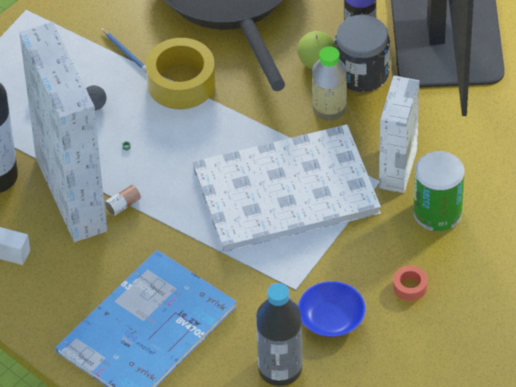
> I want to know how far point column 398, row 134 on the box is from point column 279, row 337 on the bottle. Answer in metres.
~0.4 m
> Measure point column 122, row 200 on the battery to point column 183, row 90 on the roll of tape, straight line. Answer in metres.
~0.22 m
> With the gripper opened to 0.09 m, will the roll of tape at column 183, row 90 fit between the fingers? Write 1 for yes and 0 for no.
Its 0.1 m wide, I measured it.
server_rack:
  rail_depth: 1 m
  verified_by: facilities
0
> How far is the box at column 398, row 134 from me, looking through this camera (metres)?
~3.93 m
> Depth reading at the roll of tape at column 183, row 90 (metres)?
~4.09 m
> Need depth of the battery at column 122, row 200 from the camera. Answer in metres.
~3.99 m
